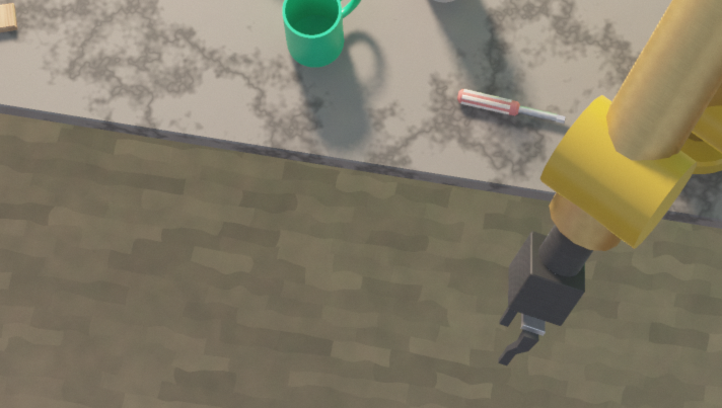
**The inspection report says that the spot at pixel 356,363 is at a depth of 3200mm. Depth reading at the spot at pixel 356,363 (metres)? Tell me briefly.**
3.2 m, going by the figure you gave.

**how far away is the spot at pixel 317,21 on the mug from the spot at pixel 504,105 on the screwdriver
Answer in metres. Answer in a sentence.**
It comes to 0.23 m.

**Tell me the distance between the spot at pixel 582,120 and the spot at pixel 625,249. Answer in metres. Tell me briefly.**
1.23 m

